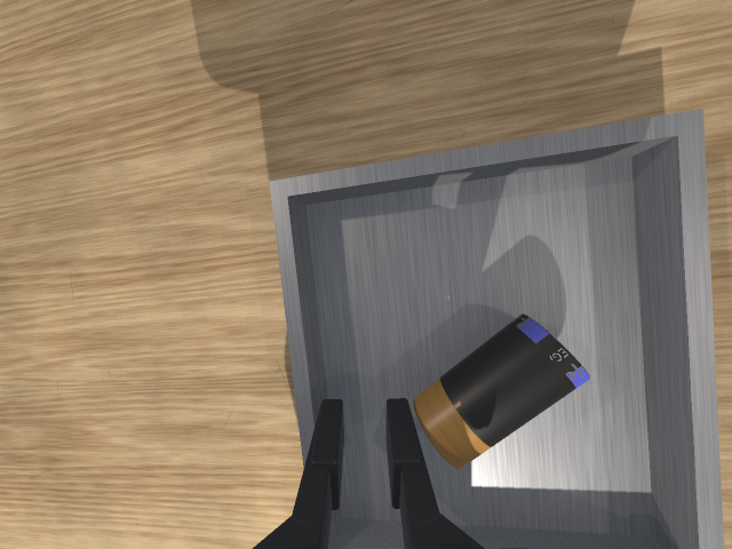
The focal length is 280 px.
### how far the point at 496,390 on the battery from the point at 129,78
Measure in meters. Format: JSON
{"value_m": 0.202}

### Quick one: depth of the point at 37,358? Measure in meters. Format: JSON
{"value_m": 0.15}

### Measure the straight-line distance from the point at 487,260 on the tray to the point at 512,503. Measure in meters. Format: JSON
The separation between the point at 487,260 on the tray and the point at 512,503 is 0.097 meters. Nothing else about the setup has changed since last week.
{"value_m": 0.097}

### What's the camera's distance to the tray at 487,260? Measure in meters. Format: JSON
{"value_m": 0.105}

